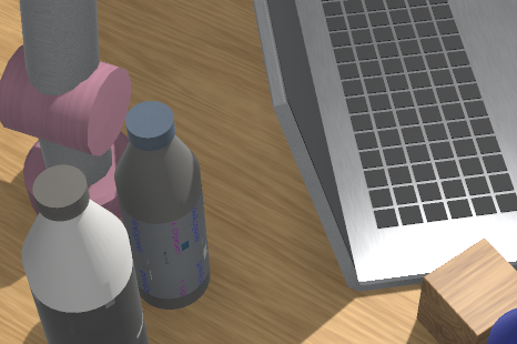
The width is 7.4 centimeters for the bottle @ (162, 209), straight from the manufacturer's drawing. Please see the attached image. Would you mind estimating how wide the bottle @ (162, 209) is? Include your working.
Actual span = 7.4 cm (from the question)
Answer: 7.4 cm
